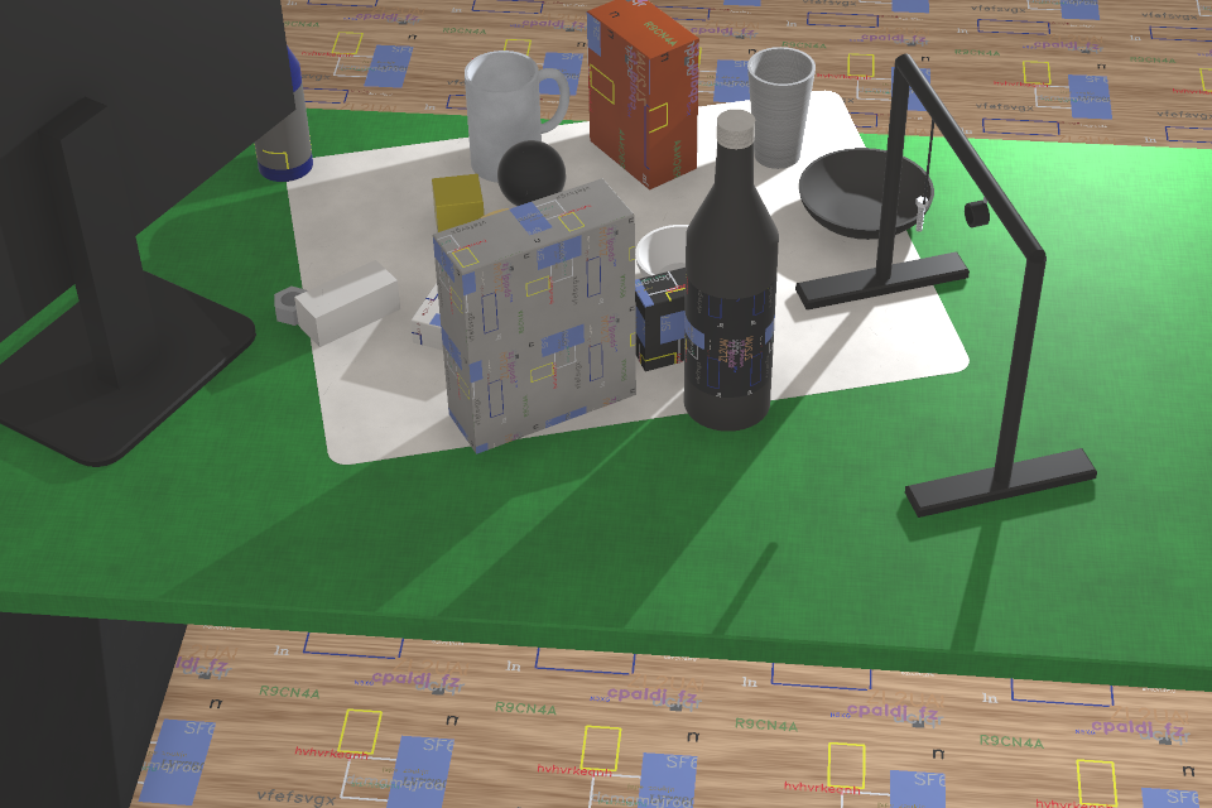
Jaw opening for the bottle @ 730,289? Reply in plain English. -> 0.07 m or so.
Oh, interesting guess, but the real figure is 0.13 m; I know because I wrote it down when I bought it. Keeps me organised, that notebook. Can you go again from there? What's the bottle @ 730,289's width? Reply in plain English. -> 0.13 m, as you mentioned.
